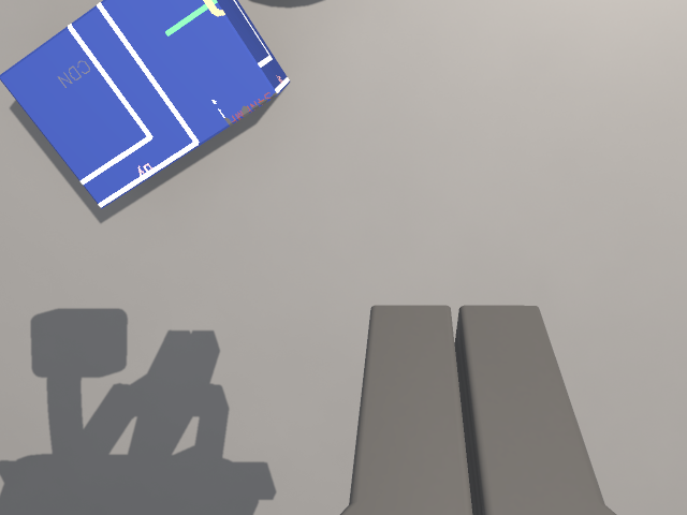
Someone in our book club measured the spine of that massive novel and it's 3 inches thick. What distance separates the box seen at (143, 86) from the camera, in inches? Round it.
11 inches
